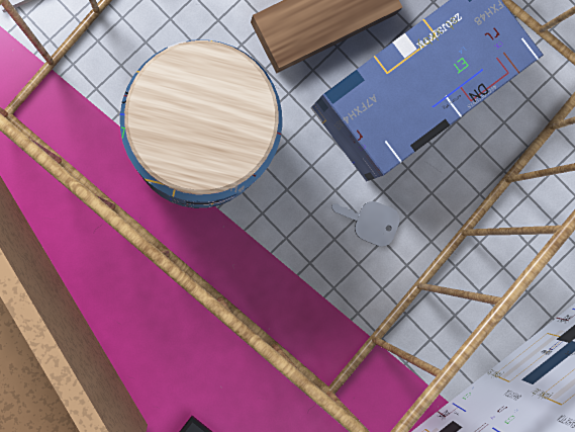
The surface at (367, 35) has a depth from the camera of 776 mm.
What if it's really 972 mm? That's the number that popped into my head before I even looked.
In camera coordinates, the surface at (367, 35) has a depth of 776 mm.
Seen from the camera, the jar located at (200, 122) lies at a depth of 613 mm.
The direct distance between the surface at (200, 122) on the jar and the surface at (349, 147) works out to 154 mm.
